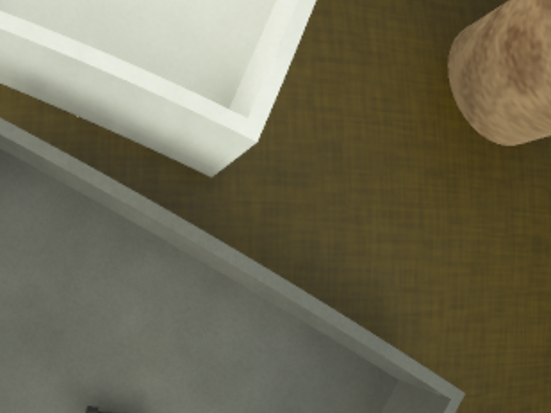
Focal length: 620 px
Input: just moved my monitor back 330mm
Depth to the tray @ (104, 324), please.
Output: 185mm.
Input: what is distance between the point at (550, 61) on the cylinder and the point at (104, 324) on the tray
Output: 163mm.
